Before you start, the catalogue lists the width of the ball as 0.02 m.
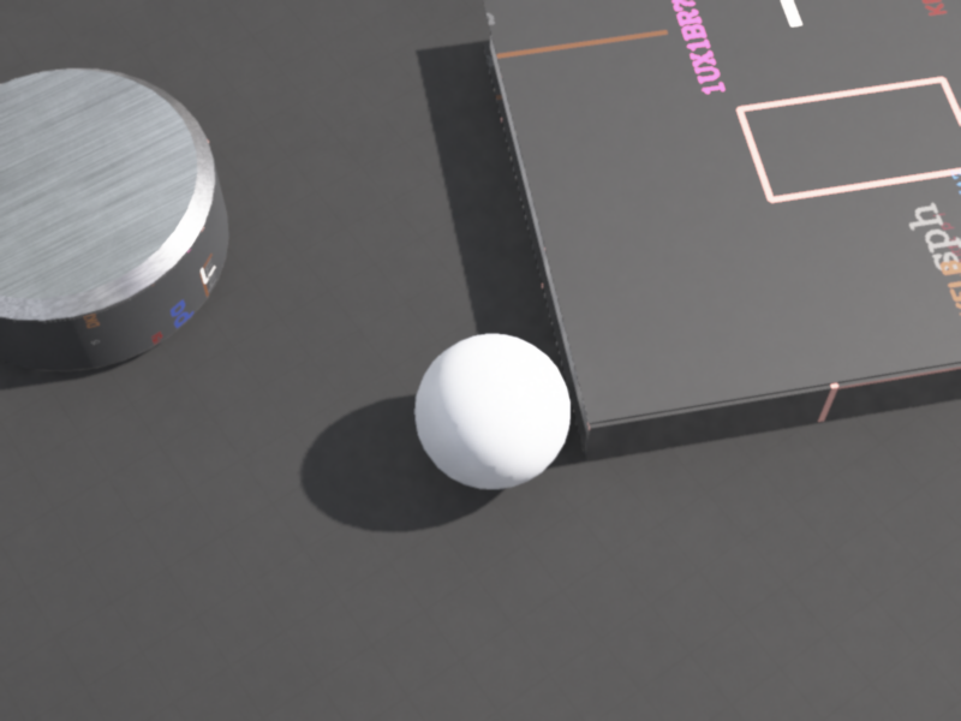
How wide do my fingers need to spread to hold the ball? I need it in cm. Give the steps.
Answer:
Real size ≈ 2.0 cm (your figure)
There's nothing to calculate: the width is 2.0 cm.
